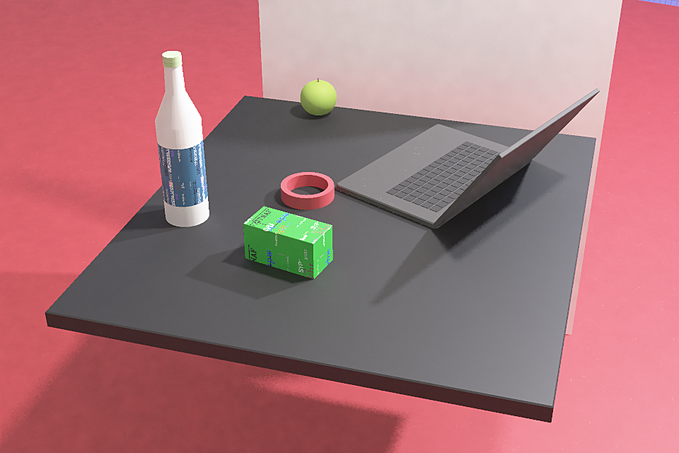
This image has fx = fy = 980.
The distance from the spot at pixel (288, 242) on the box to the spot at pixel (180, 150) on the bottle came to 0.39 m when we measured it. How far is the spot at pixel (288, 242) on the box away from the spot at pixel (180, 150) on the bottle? 0.39 m
